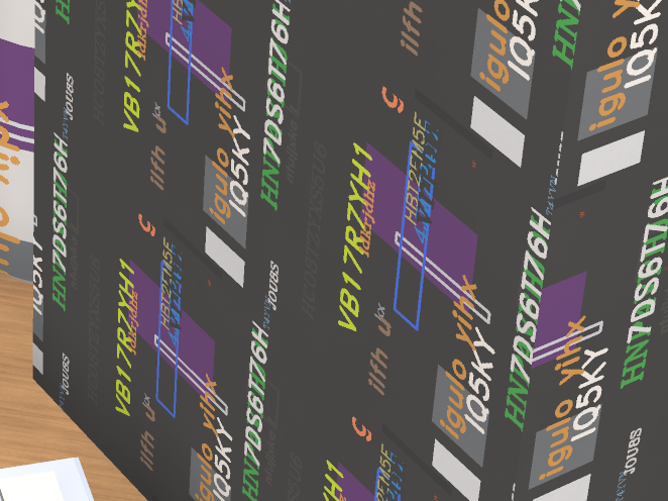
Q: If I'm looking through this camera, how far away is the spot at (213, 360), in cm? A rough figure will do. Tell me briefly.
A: Maybe 77 cm.
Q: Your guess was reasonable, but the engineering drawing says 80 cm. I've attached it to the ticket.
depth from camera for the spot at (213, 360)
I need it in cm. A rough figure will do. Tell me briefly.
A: 80 cm from the camera.
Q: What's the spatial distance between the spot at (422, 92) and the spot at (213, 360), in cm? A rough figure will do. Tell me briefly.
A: It comes to 16 cm.
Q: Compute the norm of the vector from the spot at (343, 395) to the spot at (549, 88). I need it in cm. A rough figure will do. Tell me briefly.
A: Straight line: 15 cm.
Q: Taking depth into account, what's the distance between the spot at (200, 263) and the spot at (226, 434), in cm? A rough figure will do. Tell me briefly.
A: It comes to 5 cm.
